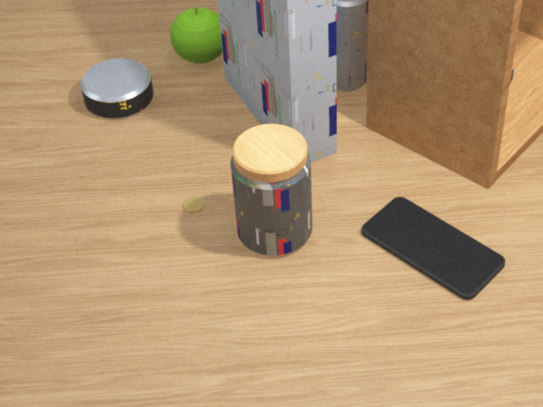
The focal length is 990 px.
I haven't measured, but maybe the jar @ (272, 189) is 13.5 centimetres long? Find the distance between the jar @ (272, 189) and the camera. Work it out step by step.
Physical size ≈ 13.7 cm
Edges: (269, 124), (273, 255)
Apparent size = √((273 - 269)² + (255 - 124)²) = 131 px
Depth = focal length × physical size / apparent size = 990 × 13.7 / 131 = 103.5 cm
